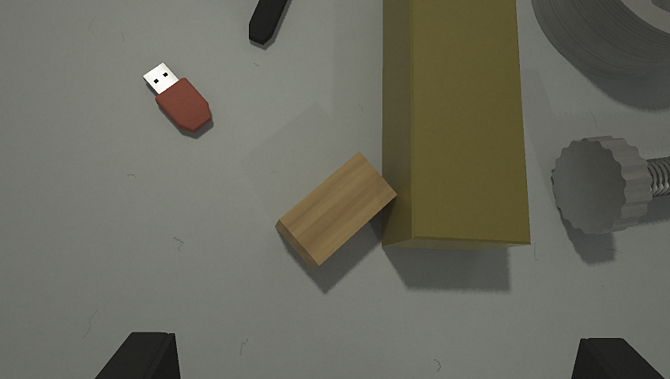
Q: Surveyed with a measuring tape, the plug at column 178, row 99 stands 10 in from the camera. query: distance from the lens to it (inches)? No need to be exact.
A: The depth is 10 in.
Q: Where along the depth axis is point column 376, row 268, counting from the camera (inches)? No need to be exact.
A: The camera is 11 in from point column 376, row 268.
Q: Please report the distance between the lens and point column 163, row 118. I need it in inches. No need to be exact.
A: Depth: 10 in.
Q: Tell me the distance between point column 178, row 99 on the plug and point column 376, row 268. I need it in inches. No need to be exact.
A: It comes to 6 in.
